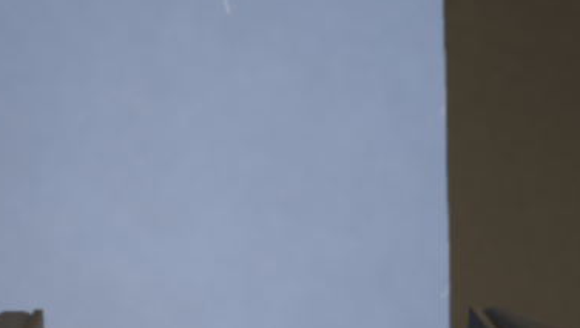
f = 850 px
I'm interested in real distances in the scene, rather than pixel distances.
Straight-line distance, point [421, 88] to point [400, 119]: 2cm.
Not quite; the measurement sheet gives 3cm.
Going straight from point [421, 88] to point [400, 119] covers 3cm.
